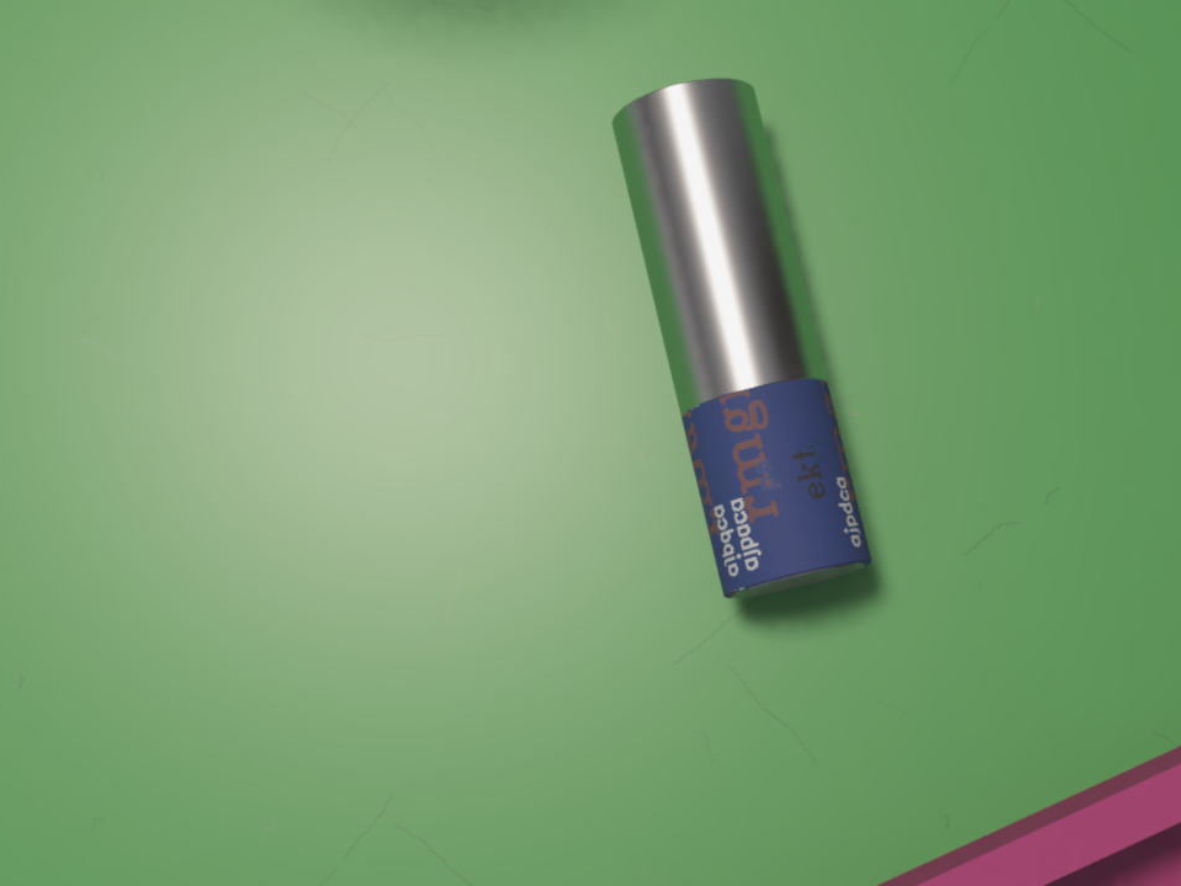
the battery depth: 27 cm
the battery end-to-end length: 7 cm
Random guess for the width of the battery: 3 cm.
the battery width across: 2 cm
